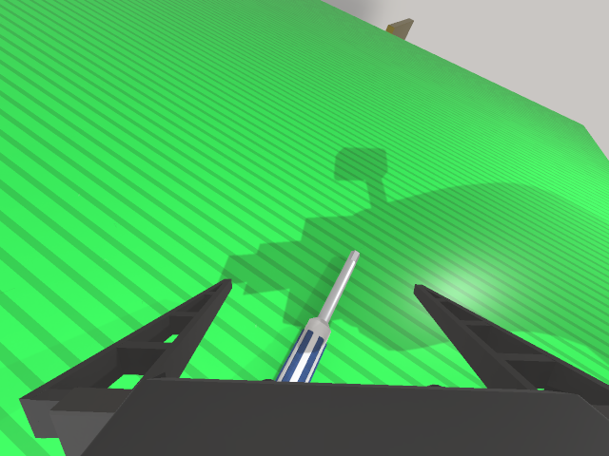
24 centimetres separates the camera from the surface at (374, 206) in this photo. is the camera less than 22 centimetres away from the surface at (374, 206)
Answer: no
